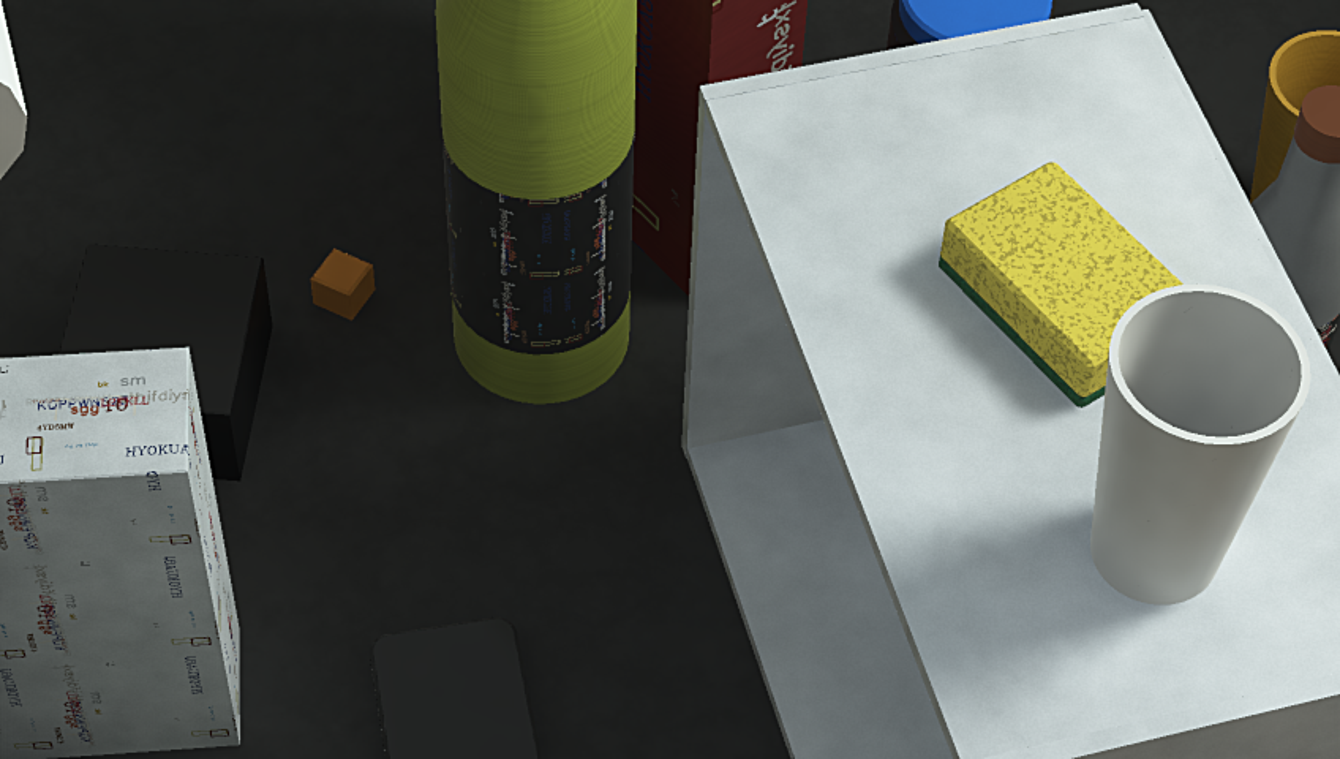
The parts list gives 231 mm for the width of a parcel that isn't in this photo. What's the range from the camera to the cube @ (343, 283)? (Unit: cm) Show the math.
Real size ~ 2.9 cm
Endpoints: (317, 273), (369, 295)
Apparent size = sqrt((369 - 317)**2 + (295 - 273)**2) = 56 px
Focal length ~ 2850 px
Depth = focal length * real size / apparent size = 2850 * 2.9 / 56 = 147.6 cm
